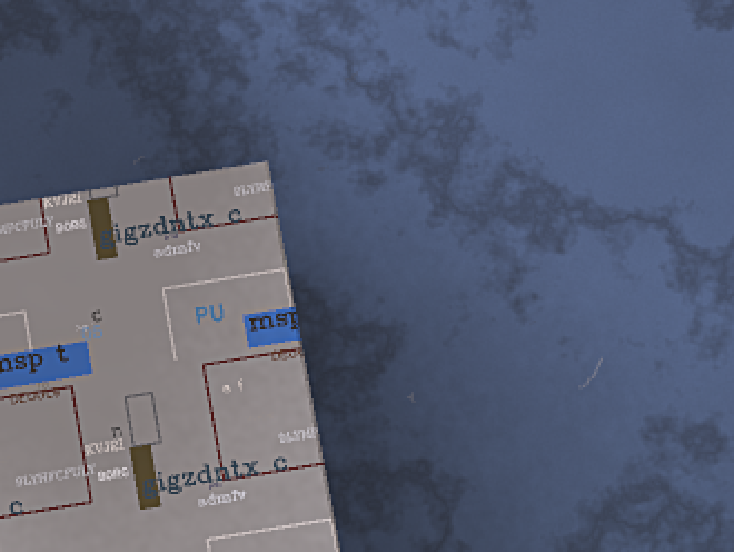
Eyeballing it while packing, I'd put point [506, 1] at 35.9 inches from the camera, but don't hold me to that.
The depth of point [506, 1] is 43 inches.
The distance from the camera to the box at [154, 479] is 38.7 inches.
